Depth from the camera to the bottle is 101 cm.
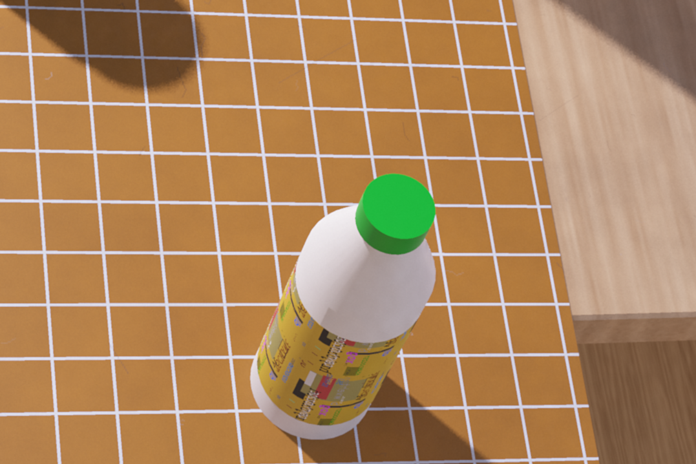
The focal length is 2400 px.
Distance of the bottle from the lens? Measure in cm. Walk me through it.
Depth = 101.0 cm, as given
No estimate is needed, so the answer is 101.0 cm.
